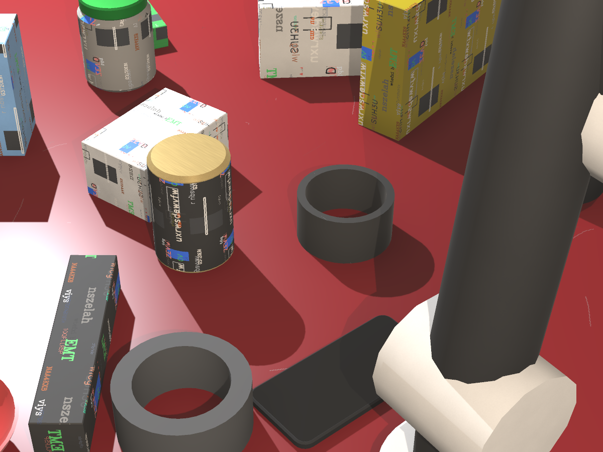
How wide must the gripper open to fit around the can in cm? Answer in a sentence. In reality, the can is 7.3 cm wide.
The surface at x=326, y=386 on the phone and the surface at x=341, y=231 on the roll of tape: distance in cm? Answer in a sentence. The straight-line distance between the surface at x=326, y=386 on the phone and the surface at x=341, y=231 on the roll of tape is 16.7 cm.
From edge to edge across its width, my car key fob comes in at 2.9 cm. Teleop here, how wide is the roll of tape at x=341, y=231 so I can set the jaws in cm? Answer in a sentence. The roll of tape at x=341, y=231 has a width of 8.9 cm.
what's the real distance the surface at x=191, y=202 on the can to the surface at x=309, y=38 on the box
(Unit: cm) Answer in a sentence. The surface at x=191, y=202 on the can and the surface at x=309, y=38 on the box are 36.7 cm apart.
